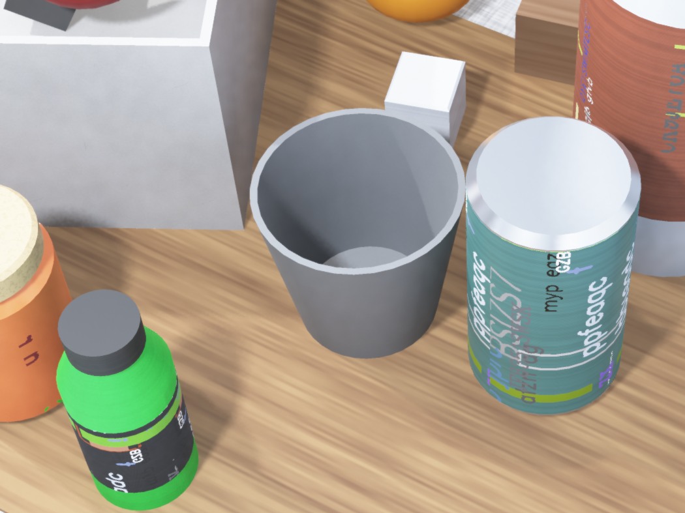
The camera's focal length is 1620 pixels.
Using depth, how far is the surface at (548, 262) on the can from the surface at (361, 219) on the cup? 15.1 cm
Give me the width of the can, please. 6.4 cm
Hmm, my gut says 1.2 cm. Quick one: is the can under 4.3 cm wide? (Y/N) N
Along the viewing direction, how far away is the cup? 72.7 cm
